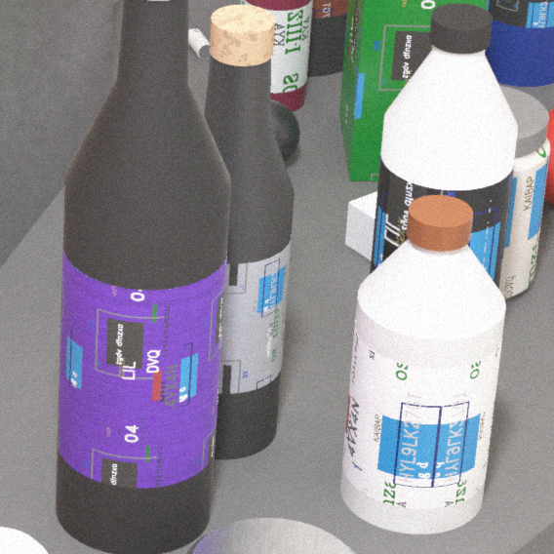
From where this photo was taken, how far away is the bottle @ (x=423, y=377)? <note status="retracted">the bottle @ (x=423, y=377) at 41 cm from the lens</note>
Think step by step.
Physical span ≈ 16.8 cm
Edge pixels: (409, 532), (441, 195)
Span in pixels = sqrt((441 - 409)^2 + (532 - 195)^2) = 339 px
Focal length ≈ 3160 px
Depth = focal length * physical span / span in pixels = 3160 * 16.8 / 339 = 156.6 cm
